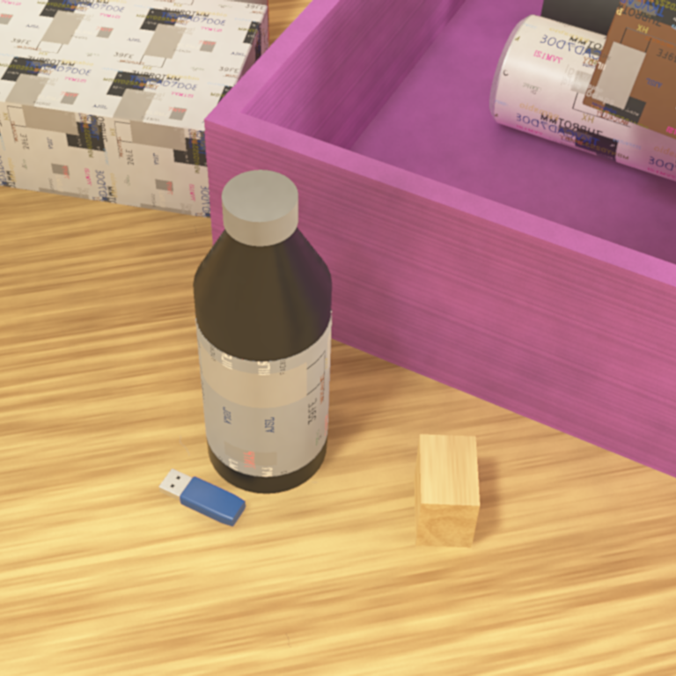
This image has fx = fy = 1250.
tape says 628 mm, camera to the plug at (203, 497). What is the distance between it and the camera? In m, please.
No need to estimate: it's 0.628m.
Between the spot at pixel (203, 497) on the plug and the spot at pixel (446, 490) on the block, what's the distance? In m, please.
It comes to 0.122m.
